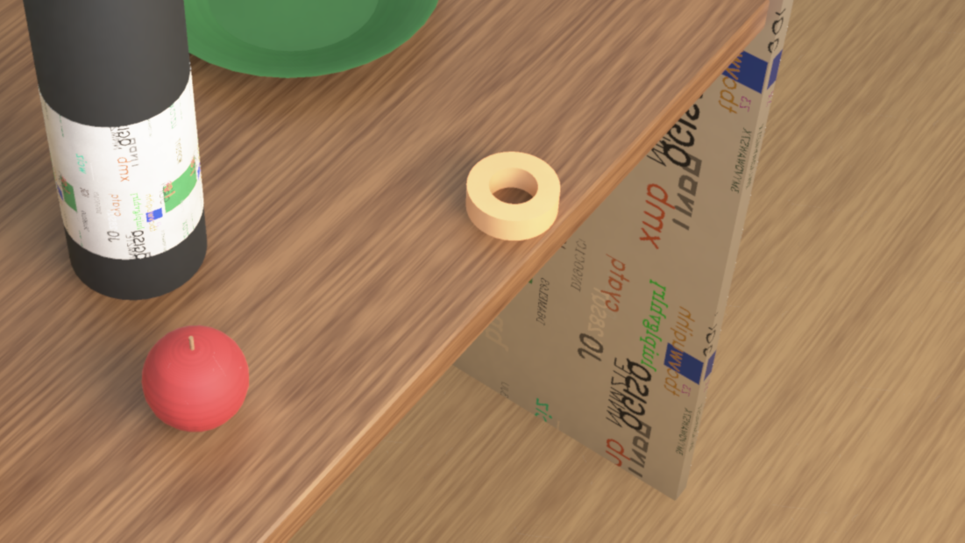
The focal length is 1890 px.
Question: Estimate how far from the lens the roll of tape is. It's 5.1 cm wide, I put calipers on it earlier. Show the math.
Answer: Actual span ~ 5.1 cm (from the question)
Edge pixels: (466, 193), (559, 198)
Span in pixels = sqrt((559 - 466)**2 + (198 - 193)**2) = 93 px
Depth = focal length * actual span / span in pixels = 1890 * 5.1 / 93 = 103.6 cm
